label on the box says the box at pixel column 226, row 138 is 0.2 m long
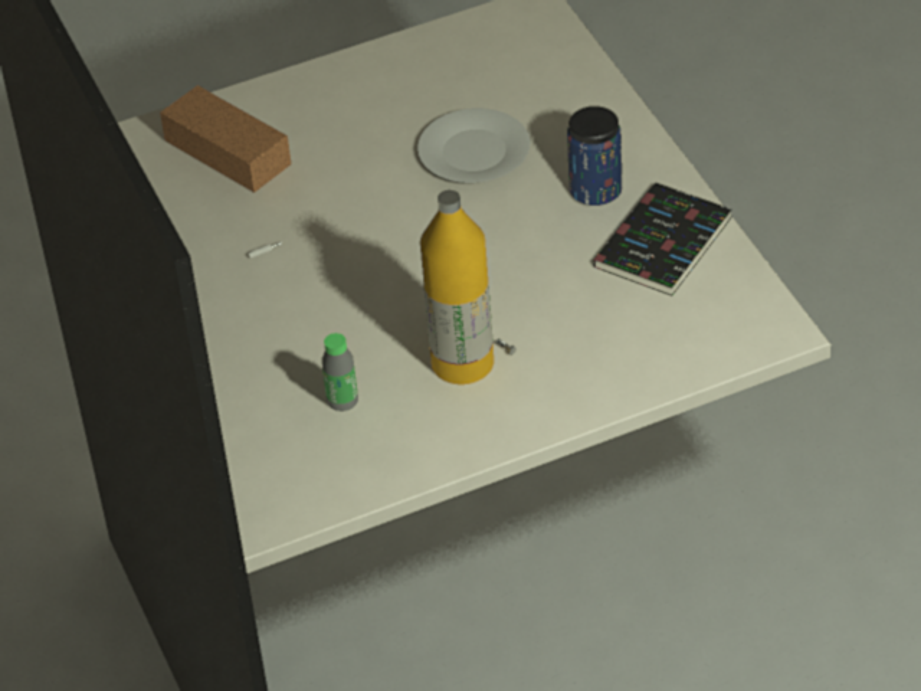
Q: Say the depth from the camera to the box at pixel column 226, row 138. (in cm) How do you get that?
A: Real size = 20.0 cm, as given
Opposite edges: (170, 106), (281, 170)
Apparent size = sqrt((281 - 170)^2 + (170 - 106)^2) = 128 px
Focal length ≈ 2770 px
Depth = focal length * real size / apparent size = 2770 * 20.0 / 128 = 432.8 cm
